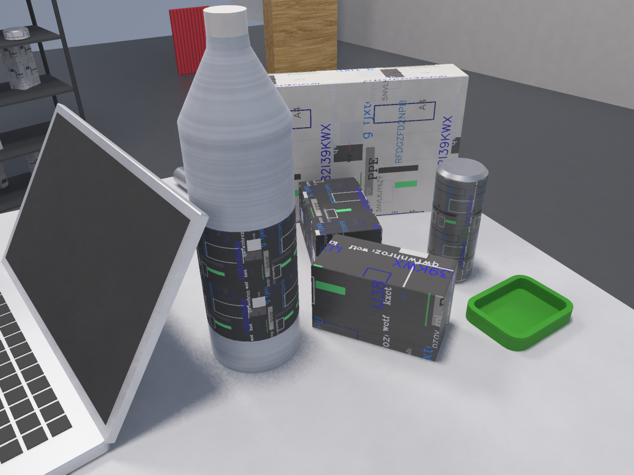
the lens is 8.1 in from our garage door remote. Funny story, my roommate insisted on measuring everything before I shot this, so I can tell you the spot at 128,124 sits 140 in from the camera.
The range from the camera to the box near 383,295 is 23.9 in.
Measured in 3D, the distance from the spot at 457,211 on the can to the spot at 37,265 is 20.8 in.
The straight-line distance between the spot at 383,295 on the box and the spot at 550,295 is 9.4 in.
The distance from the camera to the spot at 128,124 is 140 in.
